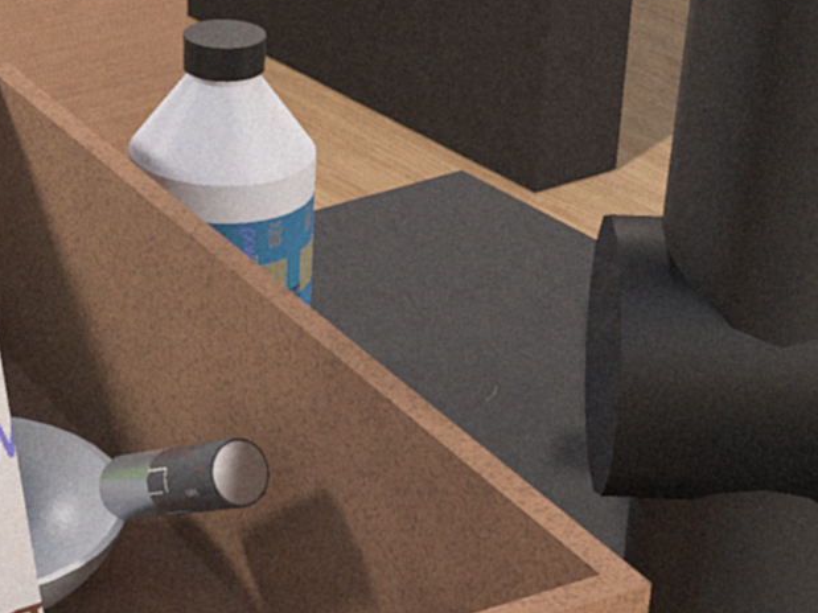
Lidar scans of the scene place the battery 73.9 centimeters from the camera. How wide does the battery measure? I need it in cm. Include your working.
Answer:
Distance from the camera ≈ 73.9 cm (from the question)
Opposite edges: (180, 446), (188, 513)
Span in pixels = √((188 − 180)² + (513 − 446)²) = 67 px
Focal length ≈ 2330 px
Real span = distance from the camera × span in pixels / focal length = 73.9 × 67 / 2330 = 2.1 cm
